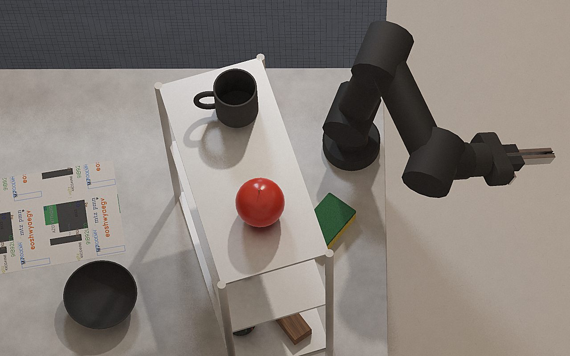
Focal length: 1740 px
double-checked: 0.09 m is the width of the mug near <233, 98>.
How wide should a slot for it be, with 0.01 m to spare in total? 0.1 m
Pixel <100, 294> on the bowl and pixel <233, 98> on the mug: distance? 0.56 m
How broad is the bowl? 0.14 m
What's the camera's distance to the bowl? 3.43 m
